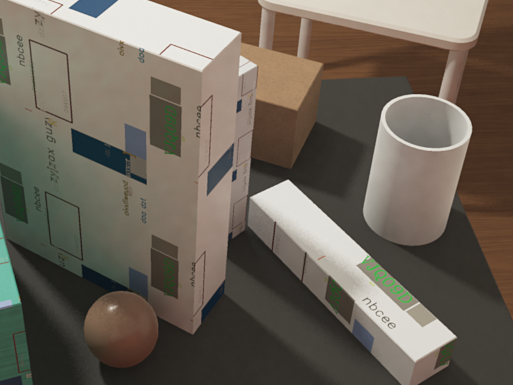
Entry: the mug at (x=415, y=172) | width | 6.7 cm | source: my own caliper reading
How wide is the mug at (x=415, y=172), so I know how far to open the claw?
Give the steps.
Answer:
Physical size ≈ 6.7 cm, as given
So the width is 6.7 cm.
